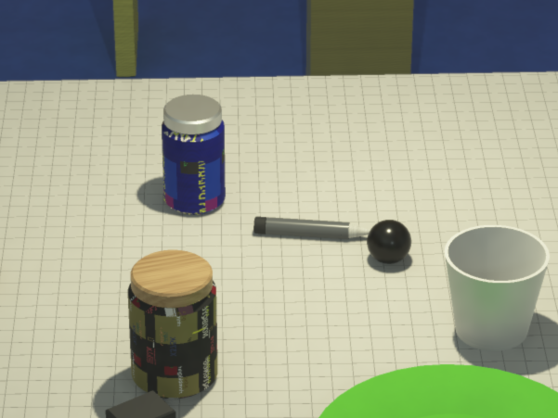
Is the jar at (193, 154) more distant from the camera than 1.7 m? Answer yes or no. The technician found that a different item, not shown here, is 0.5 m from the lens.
yes
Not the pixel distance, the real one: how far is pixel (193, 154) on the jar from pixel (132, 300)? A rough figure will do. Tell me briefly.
That's roughly 0.3 m.
